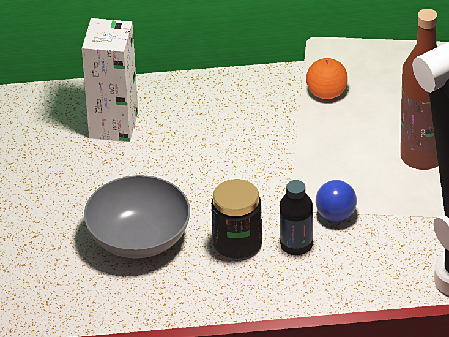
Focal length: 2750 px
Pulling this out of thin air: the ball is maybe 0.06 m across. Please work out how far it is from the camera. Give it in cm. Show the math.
True size: about 6.4 cm
Opposite edges: (315, 200), (356, 200)
Size in pixels = 356 - 315 = 41 px
Distance = focal length * true size / size in pixels = 2750 * 6.4 / 41 = 429.3 cm
